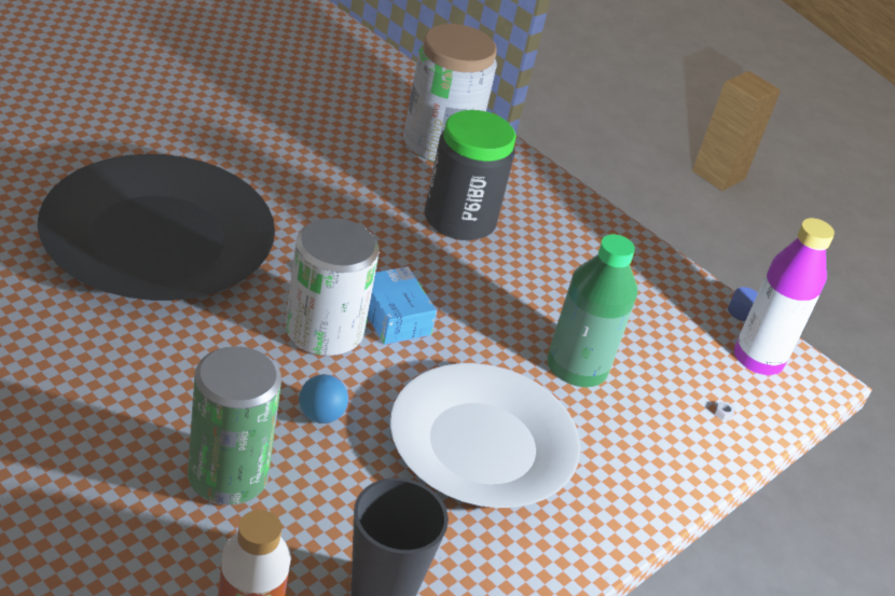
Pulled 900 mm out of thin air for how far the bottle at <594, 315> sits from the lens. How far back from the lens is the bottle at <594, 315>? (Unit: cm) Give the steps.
True span ~ 5.9 cm
Edge pixels: (565, 300), (628, 320)
Apparent span = sqrt((628 - 565)**2 + (320 - 300)**2) = 66 px
Focal length ~ 1310 px
Depth = focal length * true span / apparent span = 1310 * 5.9 / 66 = 117.1 cm
